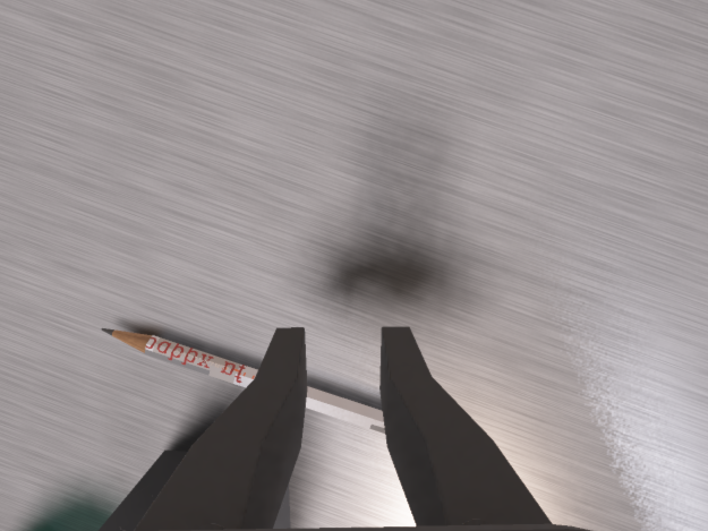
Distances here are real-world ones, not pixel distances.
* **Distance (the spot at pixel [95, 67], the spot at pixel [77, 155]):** 0.032 metres
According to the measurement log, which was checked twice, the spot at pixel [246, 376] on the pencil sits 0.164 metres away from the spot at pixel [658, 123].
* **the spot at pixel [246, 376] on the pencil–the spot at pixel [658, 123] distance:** 0.164 metres
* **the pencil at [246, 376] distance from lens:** 0.171 metres
